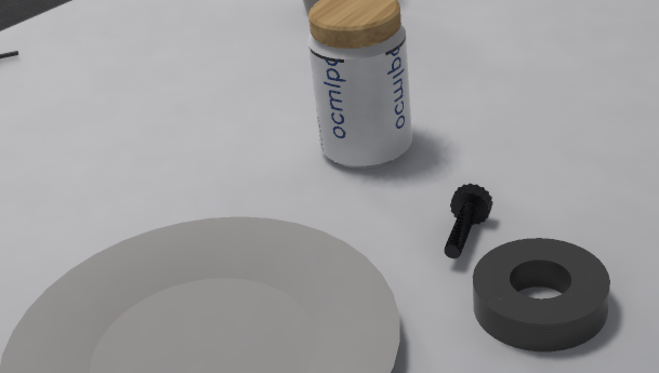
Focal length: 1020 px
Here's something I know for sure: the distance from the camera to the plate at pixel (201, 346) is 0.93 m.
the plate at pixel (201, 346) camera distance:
0.93 m
